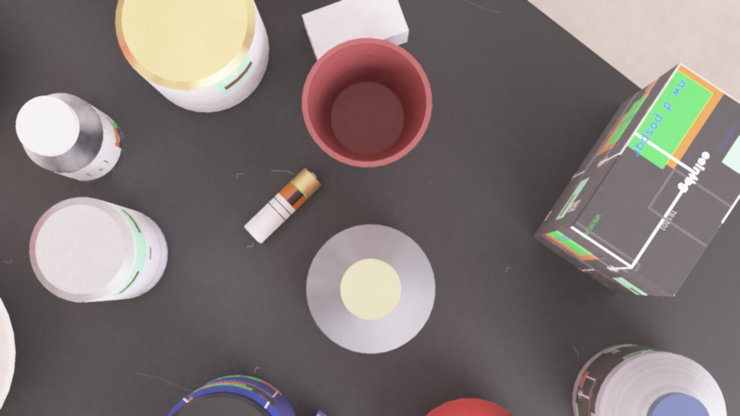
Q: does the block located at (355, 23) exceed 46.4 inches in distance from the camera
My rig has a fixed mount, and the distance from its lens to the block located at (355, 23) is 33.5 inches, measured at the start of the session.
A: No.
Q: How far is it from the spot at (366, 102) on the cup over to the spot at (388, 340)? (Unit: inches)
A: 6.9 inches.
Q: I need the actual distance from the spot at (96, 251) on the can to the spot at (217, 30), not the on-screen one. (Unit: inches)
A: 5.2 inches.
